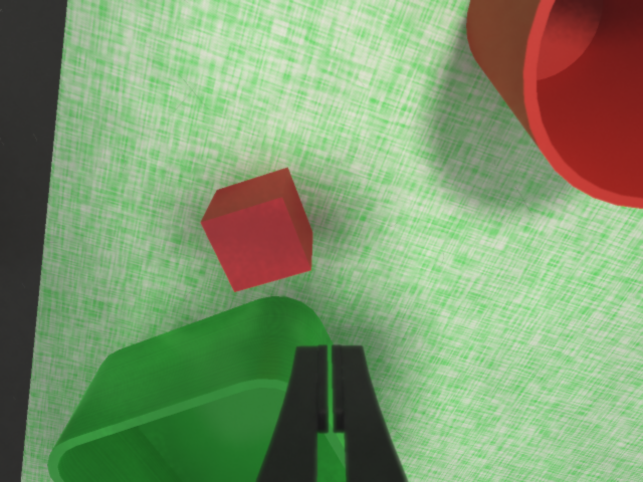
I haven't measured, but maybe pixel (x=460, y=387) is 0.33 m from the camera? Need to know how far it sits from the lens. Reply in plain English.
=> 0.307 m, roughly.
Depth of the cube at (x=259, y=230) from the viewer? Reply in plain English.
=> I'd say 0.218 m.
